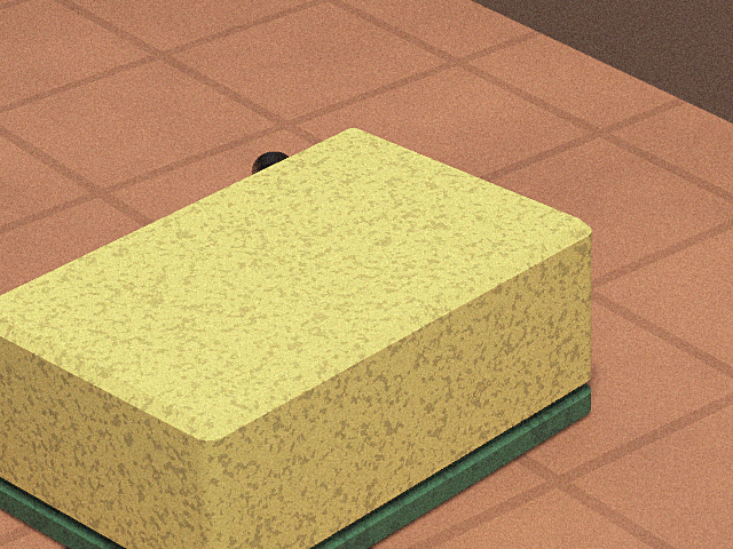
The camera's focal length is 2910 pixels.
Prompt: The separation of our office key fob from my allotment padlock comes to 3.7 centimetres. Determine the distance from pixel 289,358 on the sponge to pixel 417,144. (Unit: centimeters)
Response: About 16.4 cm

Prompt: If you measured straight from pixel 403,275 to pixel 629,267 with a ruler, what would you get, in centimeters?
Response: About 9.5 cm

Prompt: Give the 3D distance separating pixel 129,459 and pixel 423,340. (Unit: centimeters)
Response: About 5.4 cm

